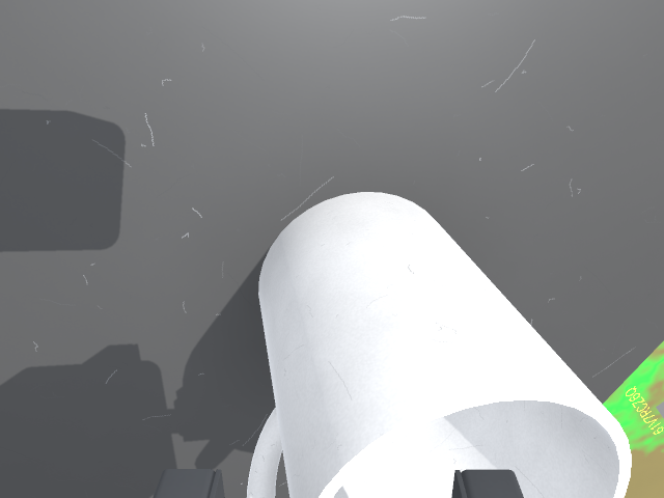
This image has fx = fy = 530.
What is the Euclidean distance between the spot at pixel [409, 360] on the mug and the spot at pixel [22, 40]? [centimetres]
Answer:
13.9 cm
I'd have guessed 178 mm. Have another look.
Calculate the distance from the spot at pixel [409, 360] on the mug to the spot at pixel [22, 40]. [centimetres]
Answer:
13.9 cm
